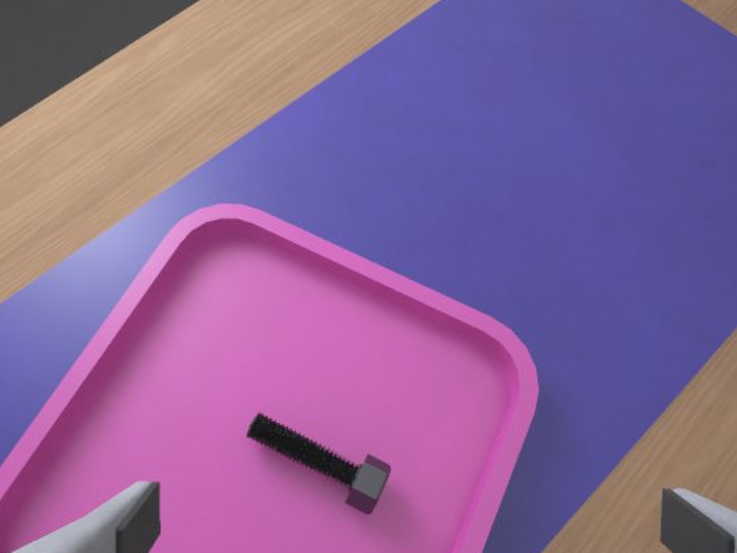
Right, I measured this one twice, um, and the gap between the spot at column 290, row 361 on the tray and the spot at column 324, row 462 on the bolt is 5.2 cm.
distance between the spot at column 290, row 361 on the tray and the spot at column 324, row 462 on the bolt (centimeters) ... 5.2
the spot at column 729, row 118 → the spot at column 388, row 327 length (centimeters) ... 23.8
